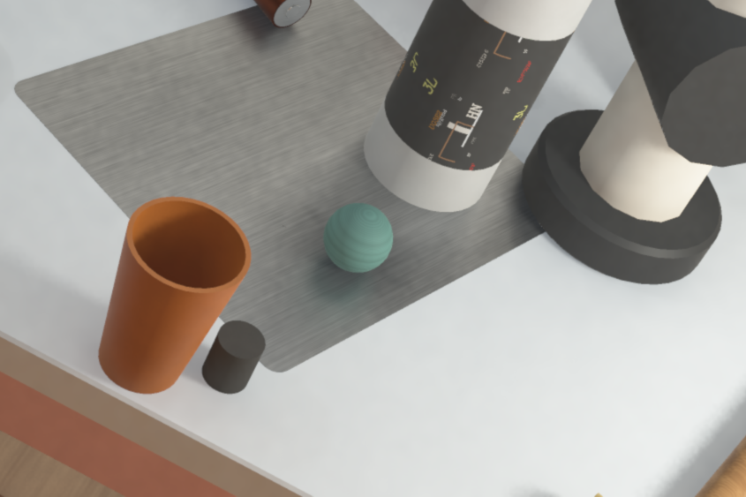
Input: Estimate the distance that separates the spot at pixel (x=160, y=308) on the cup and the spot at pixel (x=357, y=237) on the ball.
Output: 184 millimetres
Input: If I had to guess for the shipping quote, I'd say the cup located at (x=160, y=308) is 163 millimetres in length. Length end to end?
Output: 110 millimetres
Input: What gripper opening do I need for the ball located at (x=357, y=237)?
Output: 42 millimetres
